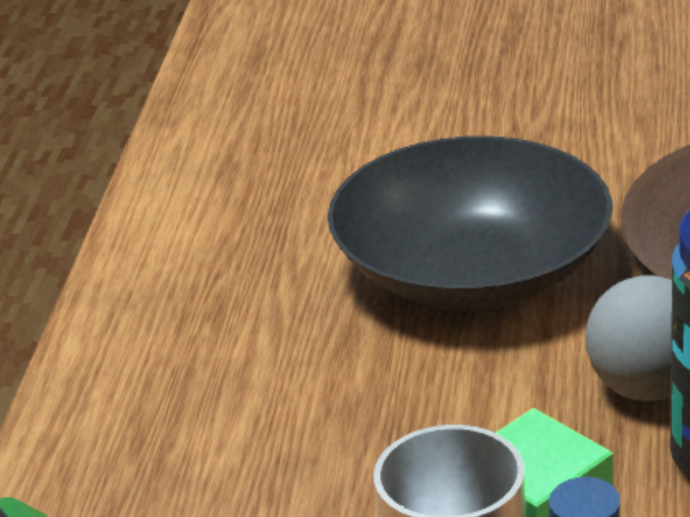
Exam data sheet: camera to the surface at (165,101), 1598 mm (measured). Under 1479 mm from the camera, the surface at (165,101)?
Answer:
nope
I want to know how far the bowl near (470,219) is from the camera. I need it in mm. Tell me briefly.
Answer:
The camera is 1413 mm from the bowl near (470,219).
